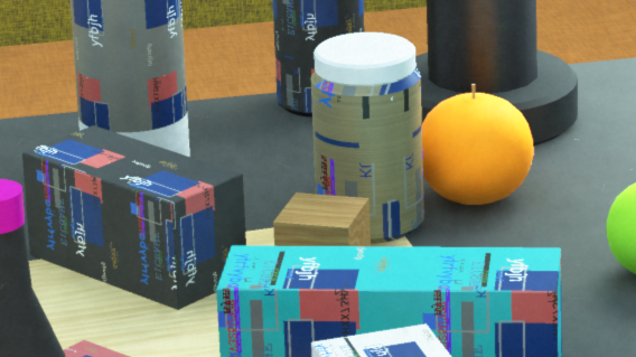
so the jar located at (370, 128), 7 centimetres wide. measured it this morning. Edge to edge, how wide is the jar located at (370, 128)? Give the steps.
Real size ≈ 7.0 cm (from the question)
So the width is 7.0 cm.
